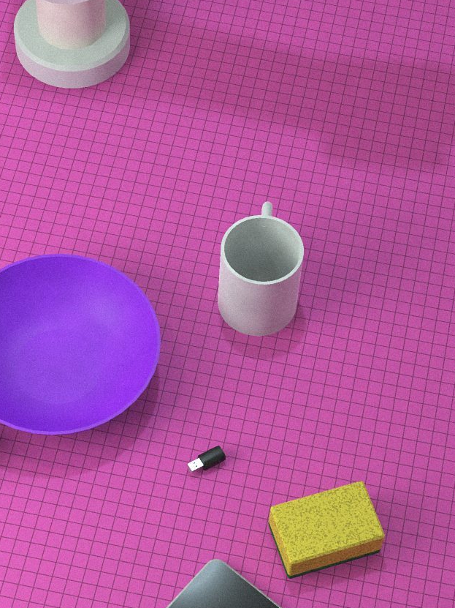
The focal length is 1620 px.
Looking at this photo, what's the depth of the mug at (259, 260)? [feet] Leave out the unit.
5.1
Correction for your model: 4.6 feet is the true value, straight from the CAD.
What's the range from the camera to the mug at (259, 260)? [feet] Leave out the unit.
4.6
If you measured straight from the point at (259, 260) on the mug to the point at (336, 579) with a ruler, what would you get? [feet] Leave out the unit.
1
